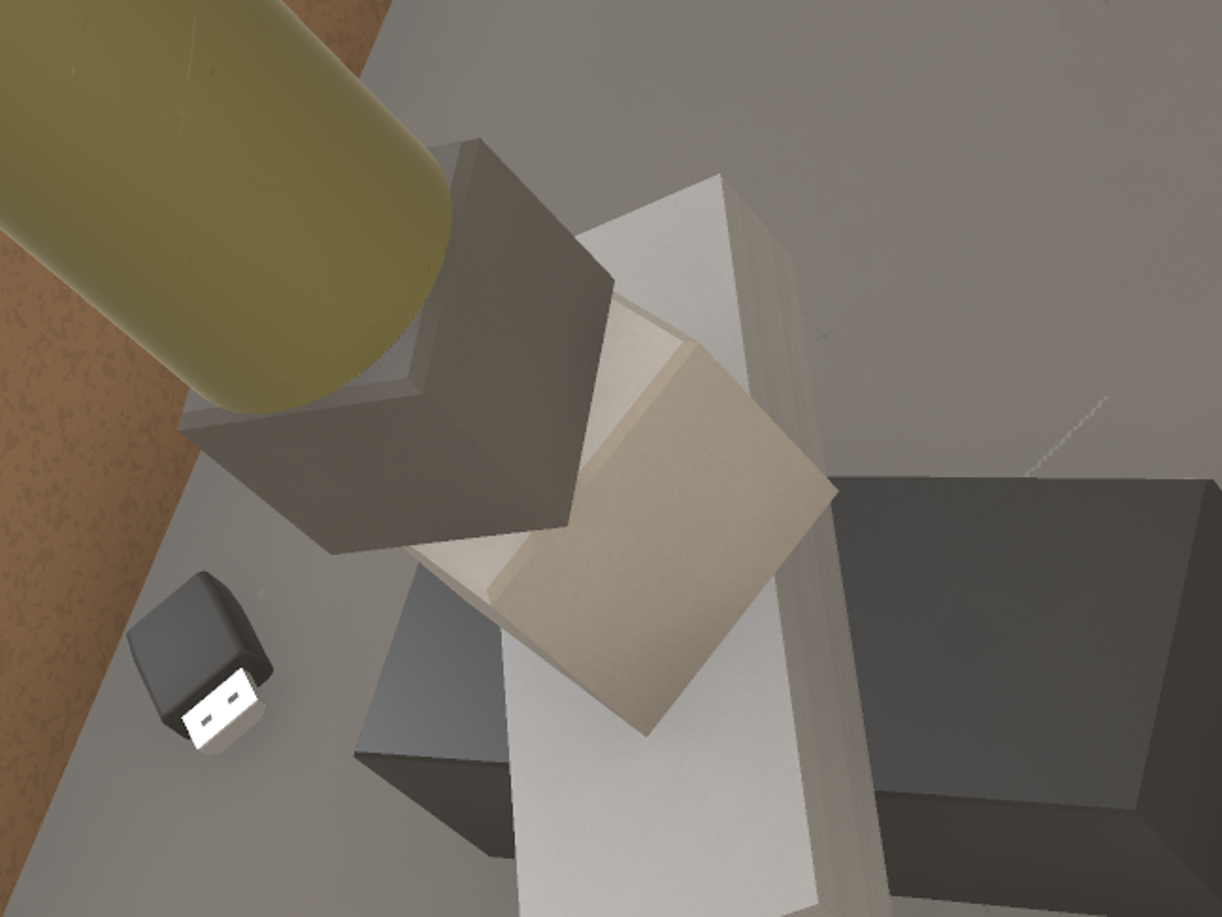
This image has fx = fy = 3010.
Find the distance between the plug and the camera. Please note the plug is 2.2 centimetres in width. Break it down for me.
Real size ~ 2.2 cm, as given
Endpoints: (155, 707), (251, 627)
Apparent size = sqrt((251 - 155)**2 + (707 - 627)**2) = 125 px
Distance = focal length * real size / apparent size = 3010 * 2.2 / 125 = 53.0 cm
